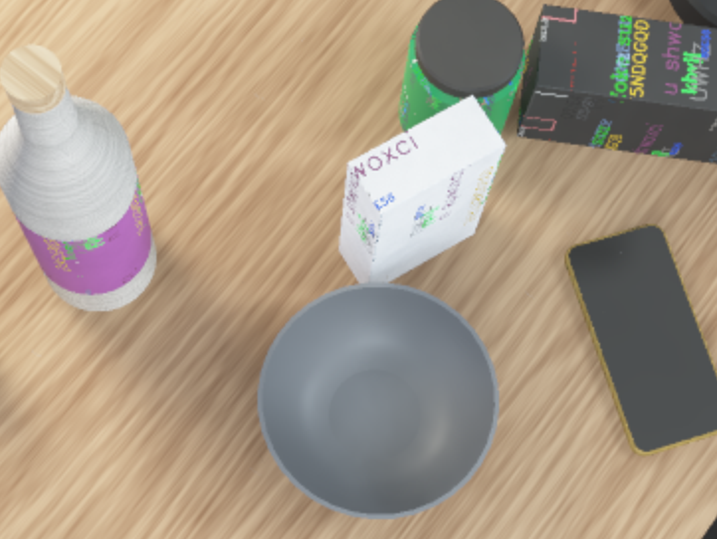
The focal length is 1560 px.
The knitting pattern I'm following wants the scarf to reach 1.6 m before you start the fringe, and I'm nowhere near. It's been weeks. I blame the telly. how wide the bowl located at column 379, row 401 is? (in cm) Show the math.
Distance from the camera ≈ 100.6 cm
Endpoints: (258, 401), (498, 401)
Size in the image = 498 - 258 = 240 px
Physical size = distance from the camera * size in the image / focal length = 100.6 * 240 / 1560 = 15.5 cm
